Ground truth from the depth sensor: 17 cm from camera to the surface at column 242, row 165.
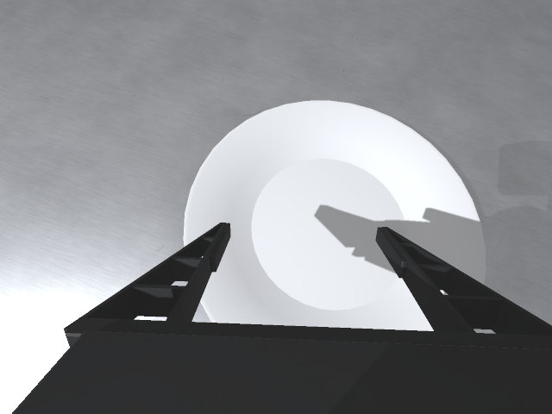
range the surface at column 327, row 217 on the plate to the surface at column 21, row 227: 18 cm.
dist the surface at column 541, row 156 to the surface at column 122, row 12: 35 cm.
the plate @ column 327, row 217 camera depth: 17 cm.
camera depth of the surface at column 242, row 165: 17 cm.
